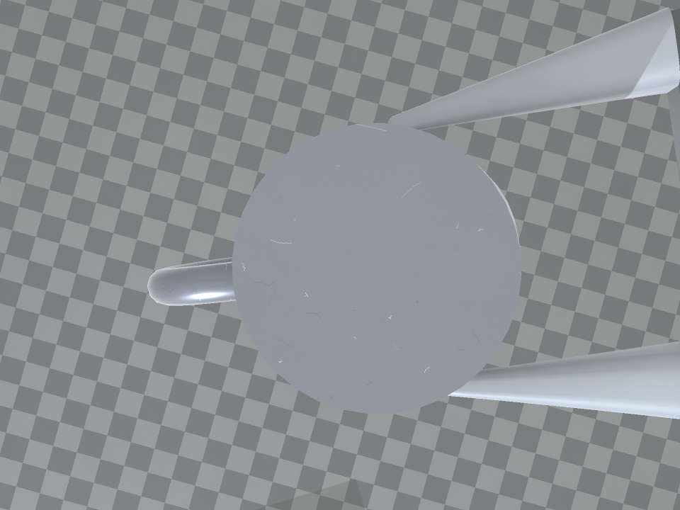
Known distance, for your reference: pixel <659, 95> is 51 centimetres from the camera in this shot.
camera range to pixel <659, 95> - 51 centimetres.
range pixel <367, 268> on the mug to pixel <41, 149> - 30 centimetres.
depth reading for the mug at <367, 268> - 25 centimetres.
